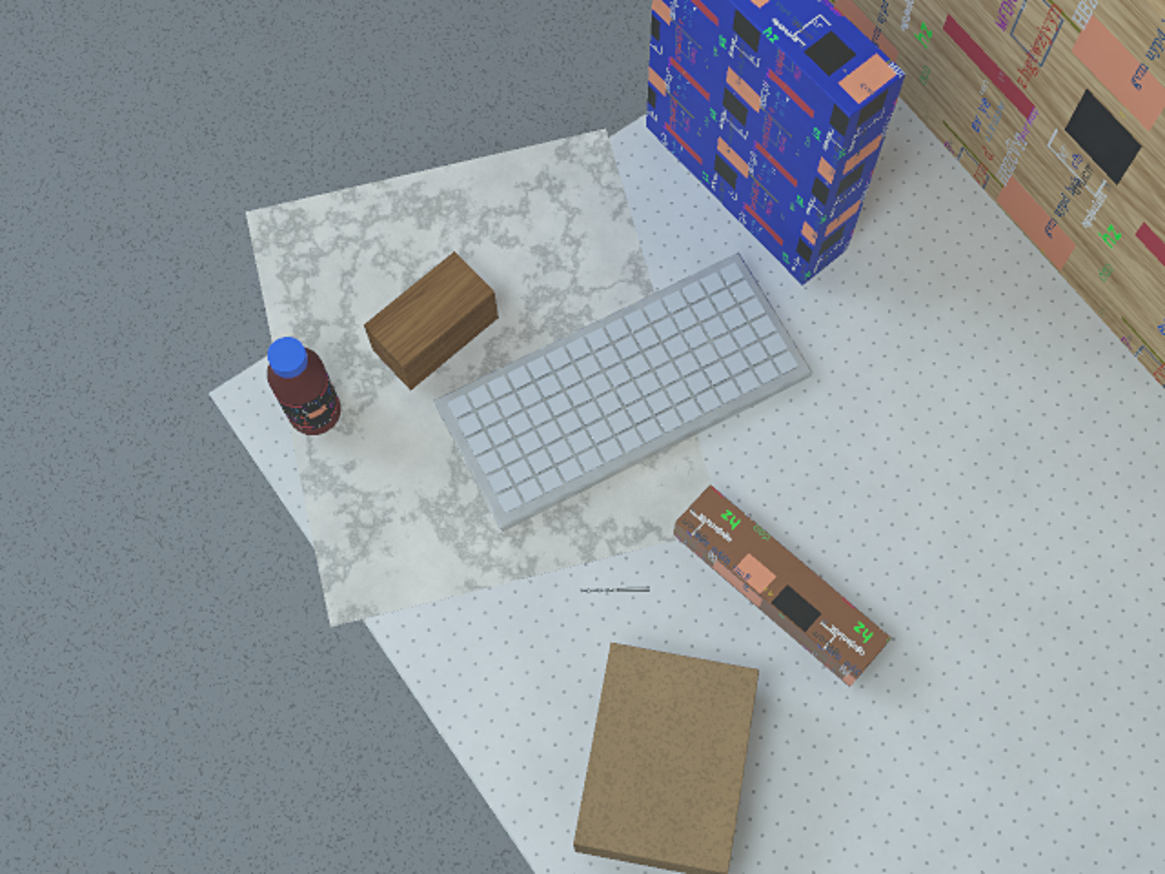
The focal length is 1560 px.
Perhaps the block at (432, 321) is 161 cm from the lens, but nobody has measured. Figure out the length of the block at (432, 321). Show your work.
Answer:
Depth ≈ 132.5 cm
Opposite edges: (382, 361), (482, 279)
Size in pixels = √((482 − 382)² + (361 − 279)²) = 129 px
Actual size = depth × size in pixels ÷ focal length = 132.5 × 129 ÷ 1560 = 11.0 cm
